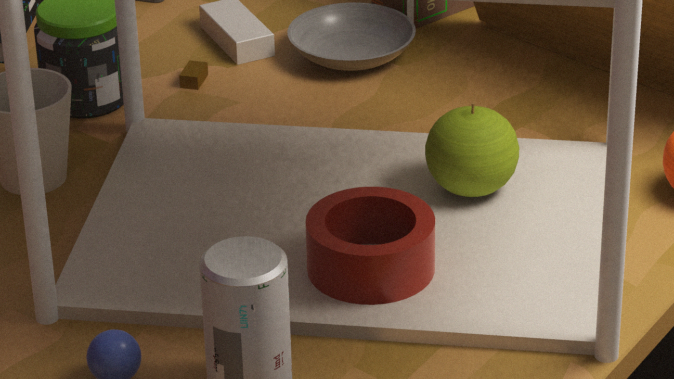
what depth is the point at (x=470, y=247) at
The camera is separated from the point at (x=470, y=247) by 1.67 metres.

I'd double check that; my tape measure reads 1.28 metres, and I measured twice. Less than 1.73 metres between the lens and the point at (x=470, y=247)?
Yes.

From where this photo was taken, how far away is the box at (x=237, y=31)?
The box at (x=237, y=31) has a depth from the camera of 1.53 metres.

